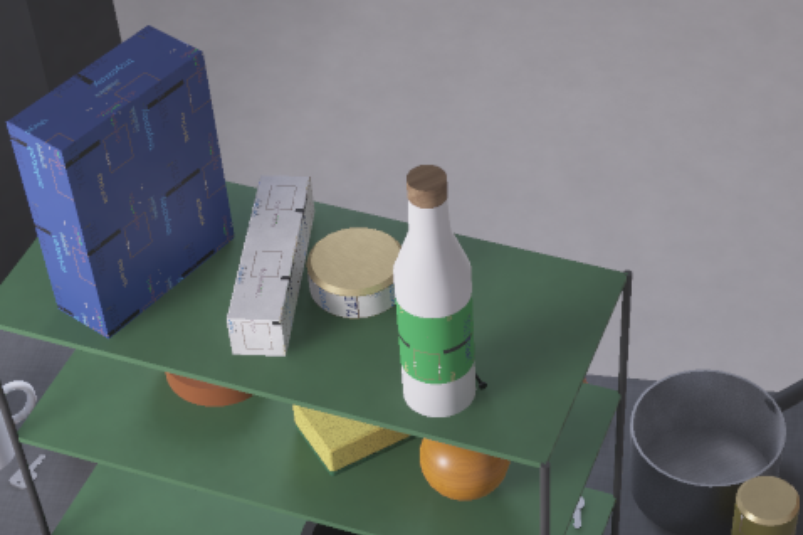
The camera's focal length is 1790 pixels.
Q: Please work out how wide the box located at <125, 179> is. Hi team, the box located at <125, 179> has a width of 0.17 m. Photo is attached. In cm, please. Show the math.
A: Actual size: about 17.0 cm, as given
So the width is 17.0 cm.
